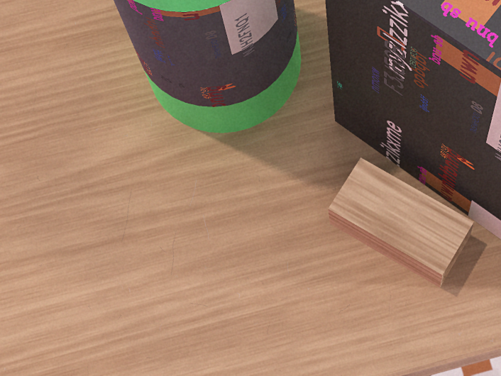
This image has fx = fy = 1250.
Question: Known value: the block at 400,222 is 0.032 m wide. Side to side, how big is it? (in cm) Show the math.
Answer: True size ≈ 3.2 cm (your figure)
Answer: 3.2 cm
